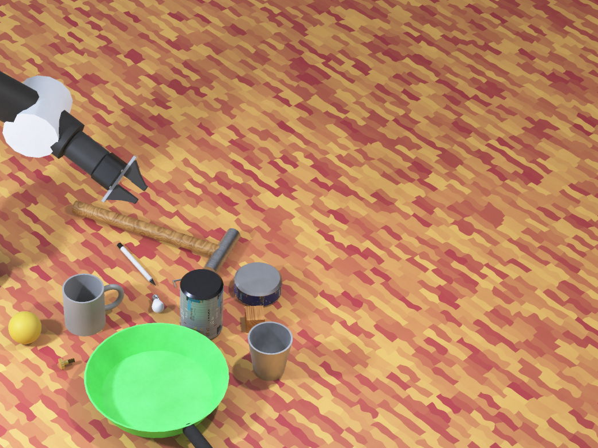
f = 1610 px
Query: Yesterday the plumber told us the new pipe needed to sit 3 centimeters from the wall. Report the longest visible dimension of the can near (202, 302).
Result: 11 centimeters
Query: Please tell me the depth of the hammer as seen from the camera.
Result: 295 centimeters
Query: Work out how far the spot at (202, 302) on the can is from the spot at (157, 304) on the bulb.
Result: 13 centimeters
